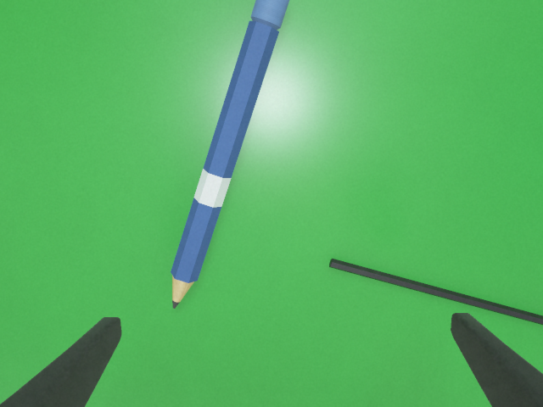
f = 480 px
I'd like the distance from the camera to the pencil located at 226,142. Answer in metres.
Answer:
0.135 m.
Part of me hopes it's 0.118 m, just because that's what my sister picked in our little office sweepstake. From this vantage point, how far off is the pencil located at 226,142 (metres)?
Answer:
0.135 m.
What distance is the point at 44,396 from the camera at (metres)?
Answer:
0.083 m.
